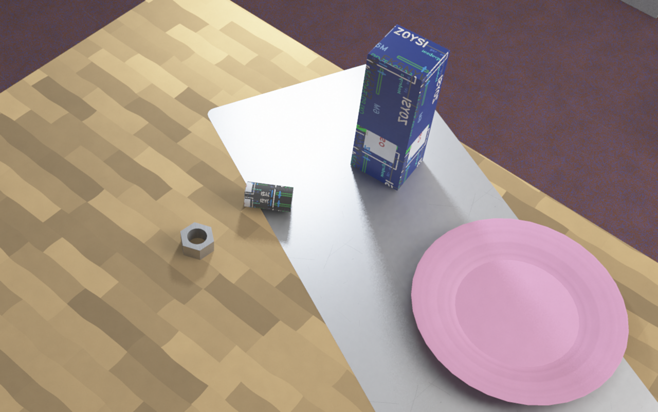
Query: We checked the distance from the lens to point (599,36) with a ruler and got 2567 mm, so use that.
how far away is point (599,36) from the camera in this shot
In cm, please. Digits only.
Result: 256.7
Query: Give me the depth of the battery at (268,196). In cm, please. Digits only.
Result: 107.1
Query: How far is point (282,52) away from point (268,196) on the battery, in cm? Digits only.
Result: 27.3
